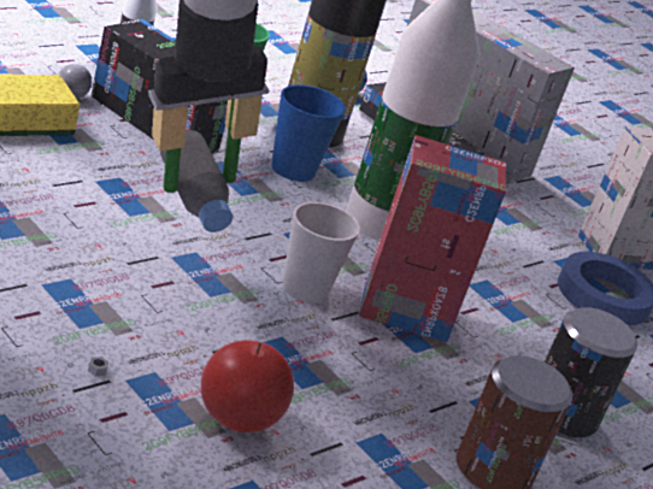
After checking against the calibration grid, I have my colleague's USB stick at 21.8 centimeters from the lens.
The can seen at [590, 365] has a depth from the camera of 122.5 centimeters.
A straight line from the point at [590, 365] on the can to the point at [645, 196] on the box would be 37.8 centimeters long.
